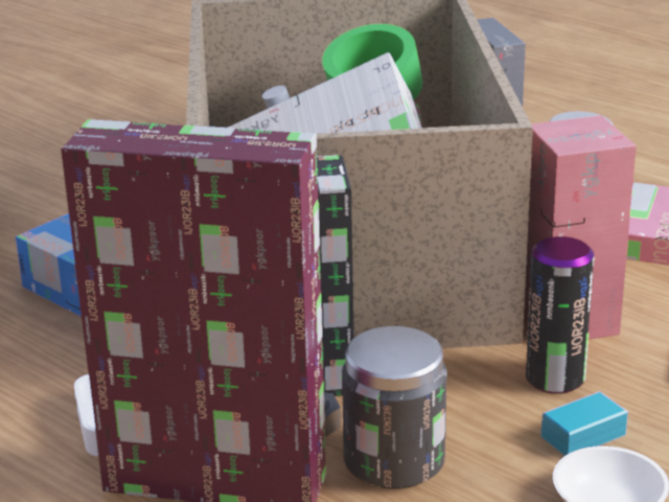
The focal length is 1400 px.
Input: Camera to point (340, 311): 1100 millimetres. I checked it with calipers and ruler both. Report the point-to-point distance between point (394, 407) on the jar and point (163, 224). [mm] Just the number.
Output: 213
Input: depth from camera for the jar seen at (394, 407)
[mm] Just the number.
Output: 988
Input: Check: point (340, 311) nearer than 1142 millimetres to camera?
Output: yep
